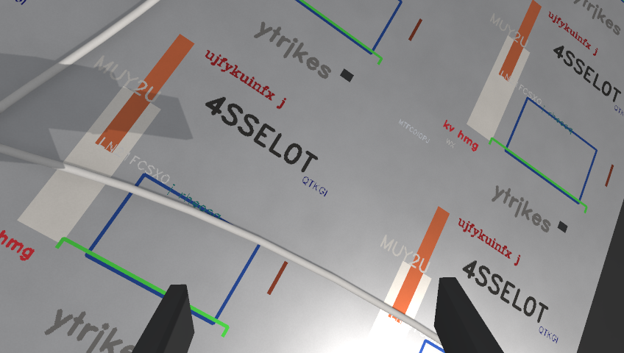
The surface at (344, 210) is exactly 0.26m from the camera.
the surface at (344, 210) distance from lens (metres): 0.26
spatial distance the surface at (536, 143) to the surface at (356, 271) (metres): 0.184
